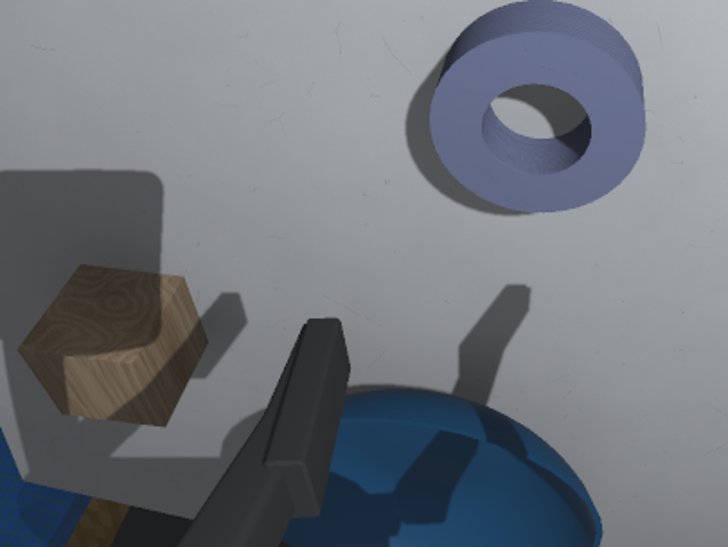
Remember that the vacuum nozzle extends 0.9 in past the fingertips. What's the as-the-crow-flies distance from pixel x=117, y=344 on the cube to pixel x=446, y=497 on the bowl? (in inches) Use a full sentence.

Measured in 3D, the distance from pixel x=117, y=344 on the cube to pixel x=446, y=497 on the bowl is 8 in.

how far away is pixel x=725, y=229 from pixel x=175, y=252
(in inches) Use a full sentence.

Measured in 3D, the distance from pixel x=175, y=252 to pixel x=725, y=229 is 8.5 in.

